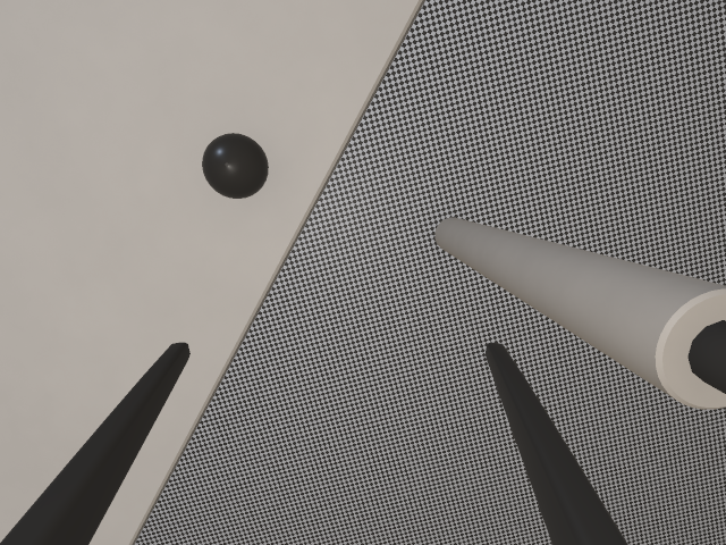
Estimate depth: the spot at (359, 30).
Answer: 27.2 cm
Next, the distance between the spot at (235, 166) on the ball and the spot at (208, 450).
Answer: 117.4 cm
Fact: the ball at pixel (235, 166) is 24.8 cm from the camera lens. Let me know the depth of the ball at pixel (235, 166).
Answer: 24.8 cm
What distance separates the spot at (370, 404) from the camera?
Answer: 119.6 cm
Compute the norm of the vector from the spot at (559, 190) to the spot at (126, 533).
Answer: 111.1 cm
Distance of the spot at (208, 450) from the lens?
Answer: 121.1 cm
